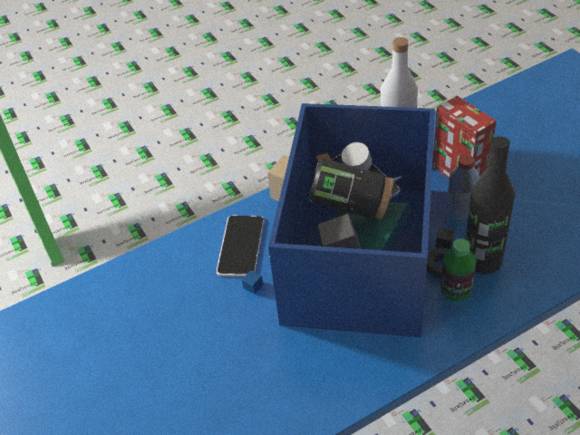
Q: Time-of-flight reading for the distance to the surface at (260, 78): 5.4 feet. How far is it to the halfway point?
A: 2.7 feet.
